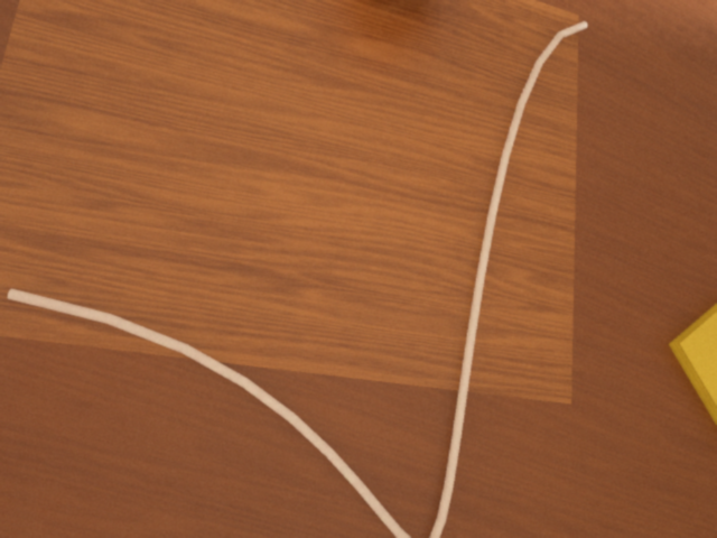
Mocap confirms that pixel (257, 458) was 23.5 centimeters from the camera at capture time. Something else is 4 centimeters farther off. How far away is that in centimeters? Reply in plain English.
Going by the figure you gave, it's 27.5 centimeters.

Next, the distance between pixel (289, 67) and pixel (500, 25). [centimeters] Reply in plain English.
Straight line: 12.9 centimeters.

